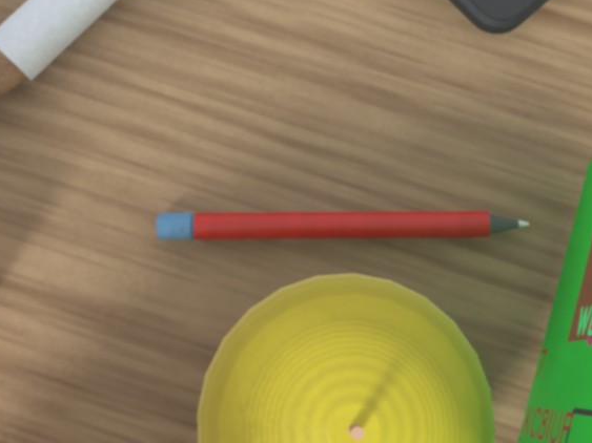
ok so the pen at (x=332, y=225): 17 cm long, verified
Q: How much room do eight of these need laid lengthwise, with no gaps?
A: 136 cm
